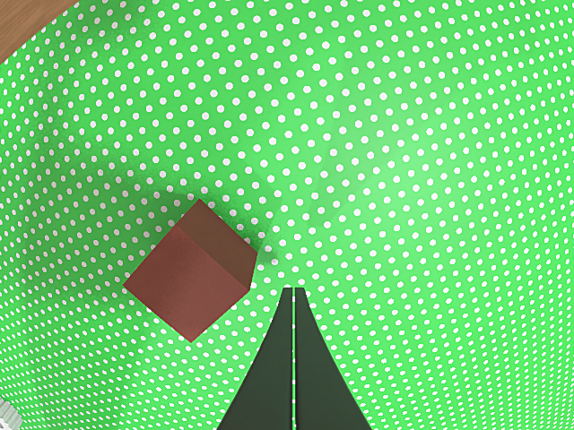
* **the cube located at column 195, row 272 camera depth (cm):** 15.6
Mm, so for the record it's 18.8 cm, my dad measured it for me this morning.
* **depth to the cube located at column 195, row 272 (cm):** 18.8
